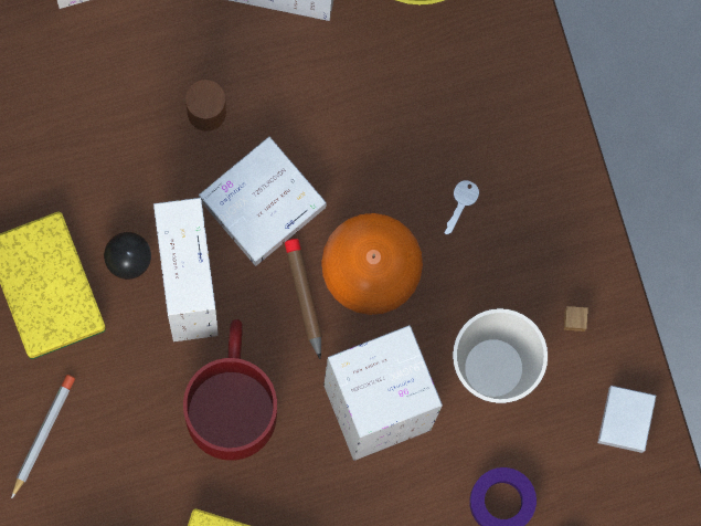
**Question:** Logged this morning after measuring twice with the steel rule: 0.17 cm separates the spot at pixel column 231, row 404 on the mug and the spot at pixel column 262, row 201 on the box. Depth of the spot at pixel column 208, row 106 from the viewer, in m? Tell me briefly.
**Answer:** 2.88 m or so.

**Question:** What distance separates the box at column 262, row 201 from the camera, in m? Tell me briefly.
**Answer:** That's 2.9 m.

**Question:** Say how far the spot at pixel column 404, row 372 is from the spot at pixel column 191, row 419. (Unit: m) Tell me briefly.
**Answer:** About 0.26 m apart.

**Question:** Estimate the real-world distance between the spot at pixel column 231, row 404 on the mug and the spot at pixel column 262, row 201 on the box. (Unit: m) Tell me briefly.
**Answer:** About 0.17 m, going by the photo. Is 0.17 cm a typo?

